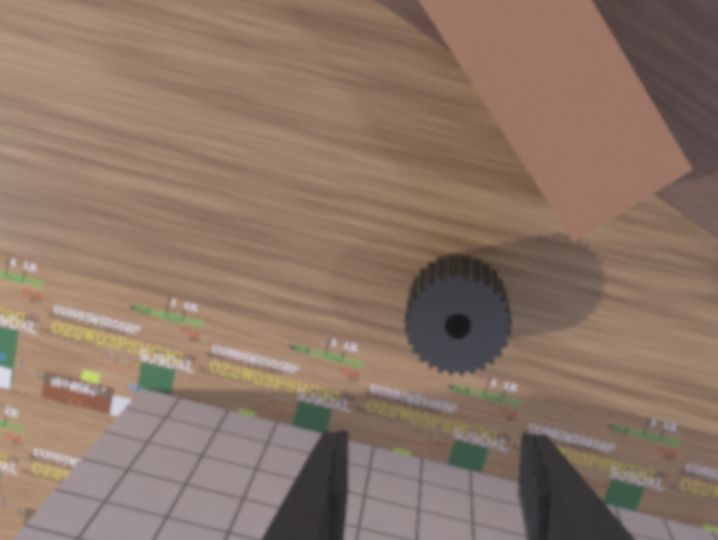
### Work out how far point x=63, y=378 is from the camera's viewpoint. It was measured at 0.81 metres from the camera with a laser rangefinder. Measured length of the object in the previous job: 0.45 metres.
According to the information above, 0.81 metres.

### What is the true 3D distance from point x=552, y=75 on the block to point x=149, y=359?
I get 0.679 metres.

